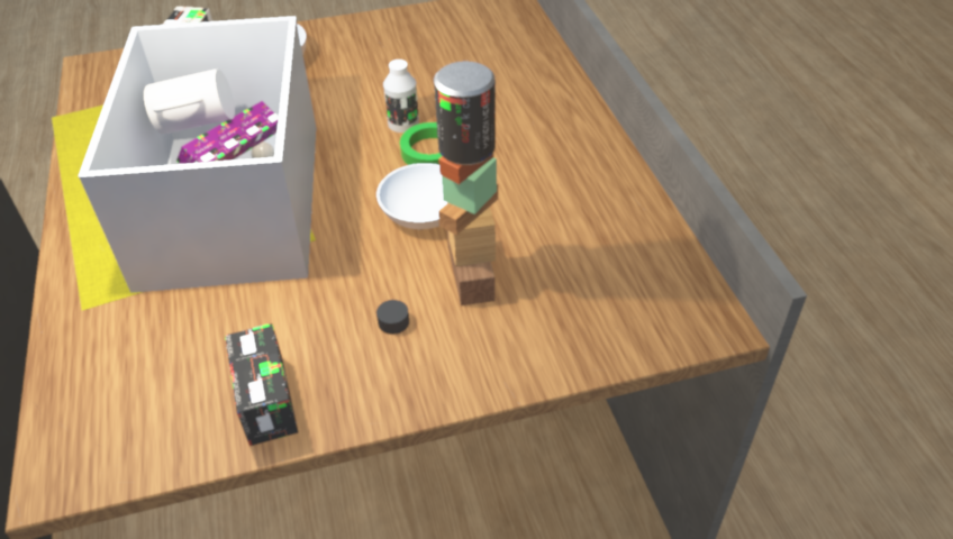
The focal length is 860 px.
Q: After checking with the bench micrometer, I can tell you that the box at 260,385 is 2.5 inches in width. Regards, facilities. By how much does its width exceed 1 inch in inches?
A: Going by the figure you gave, it's 1.5 inches.
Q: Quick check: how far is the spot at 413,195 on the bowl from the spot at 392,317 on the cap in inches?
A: I get 11.1 inches.
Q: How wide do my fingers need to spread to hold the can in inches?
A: 2.8 inches wide.
